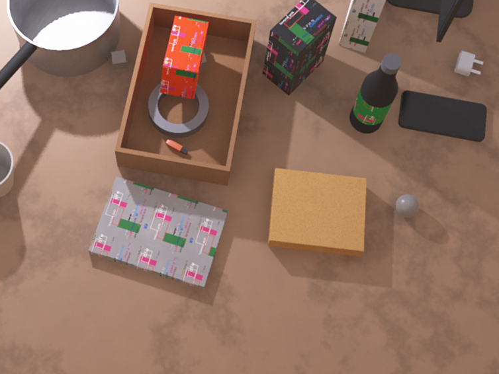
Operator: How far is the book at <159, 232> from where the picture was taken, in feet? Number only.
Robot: 5.2
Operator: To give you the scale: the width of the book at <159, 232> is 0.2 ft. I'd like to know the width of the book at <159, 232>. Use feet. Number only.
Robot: 0.2
